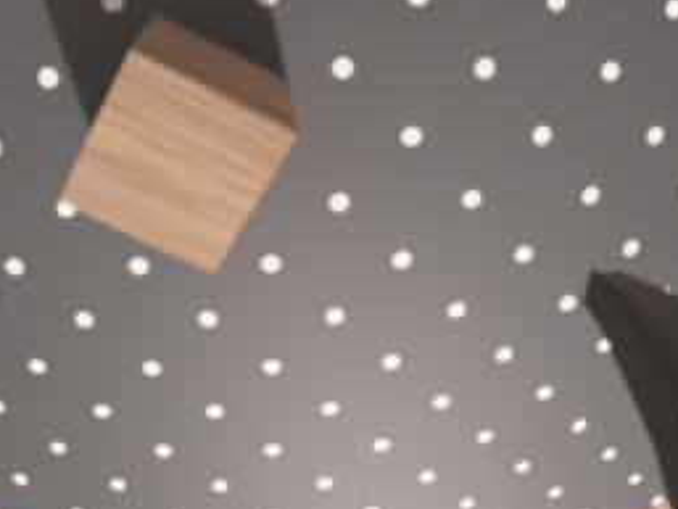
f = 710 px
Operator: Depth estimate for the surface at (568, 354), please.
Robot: Roughly 0.22 metres.
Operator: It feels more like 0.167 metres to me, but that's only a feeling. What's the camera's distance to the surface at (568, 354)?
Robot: Estimated at 0.22 metres.
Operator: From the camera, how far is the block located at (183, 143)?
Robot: It's roughly 0.133 metres from the lens.
